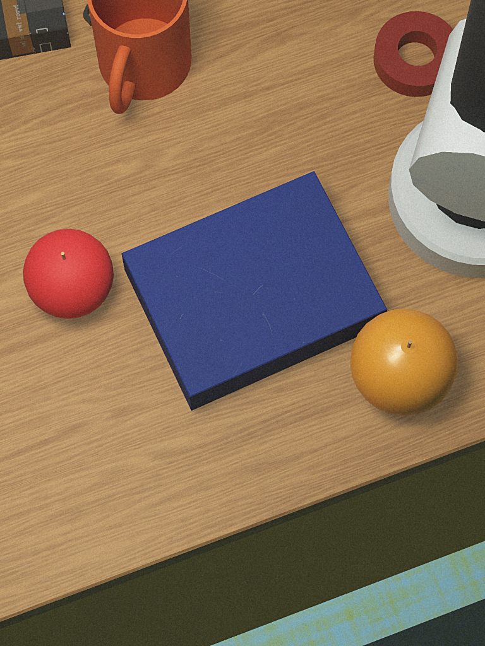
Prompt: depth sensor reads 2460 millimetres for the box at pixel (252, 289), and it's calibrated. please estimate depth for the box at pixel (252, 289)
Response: 2460 millimetres

